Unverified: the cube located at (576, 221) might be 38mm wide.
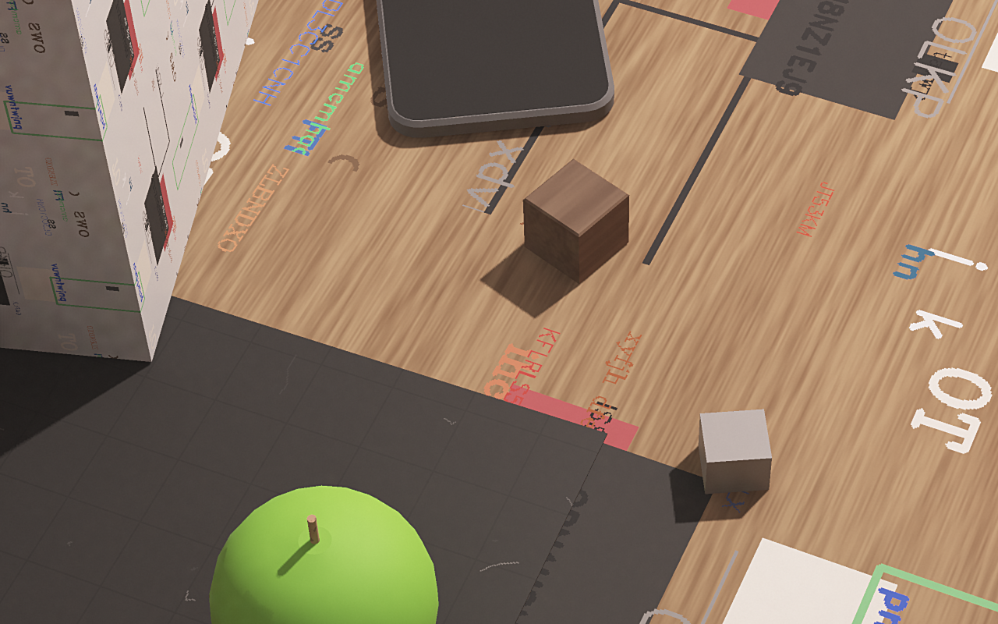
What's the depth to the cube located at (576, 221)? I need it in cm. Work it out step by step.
Physical size: about 3.5 cm
Edge pixels: (533, 191), (619, 249)
Size in pixels = sqrt((619 - 533)^2 + (249 - 191)^2) = 104 px
Focal length: about 2480 px
Depth = focal length * physical size / size in pixels = 2480 * 3.5 / 104 = 83.5 cm
